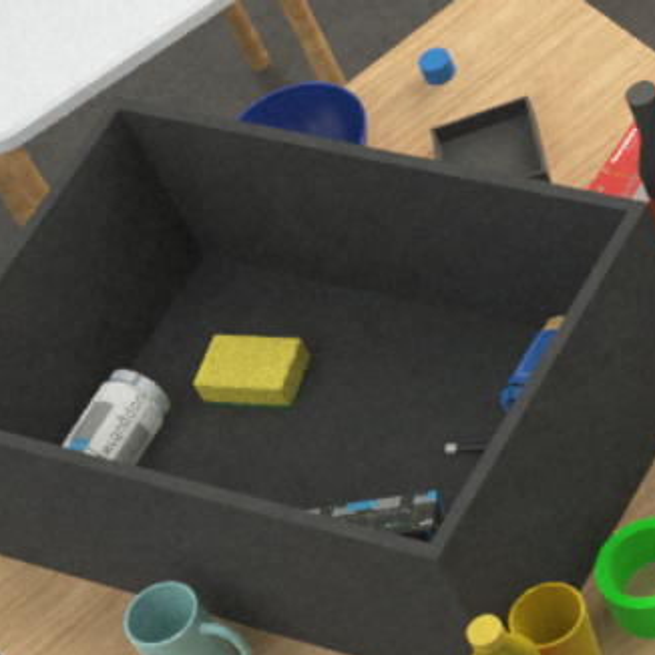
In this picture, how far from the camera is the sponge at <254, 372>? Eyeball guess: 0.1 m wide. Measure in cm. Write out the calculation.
Physical size ≈ 6.9 cm
Opposite edges: (252, 405), (255, 337)
Apparent size = sqrt((255 - 252)^2 + (405 - 337)^2) = 68 px
Focal length ≈ 3210 px
Distance = focal length * physical size / apparent size = 3210 * 6.9 / 68 = 325.7 cm
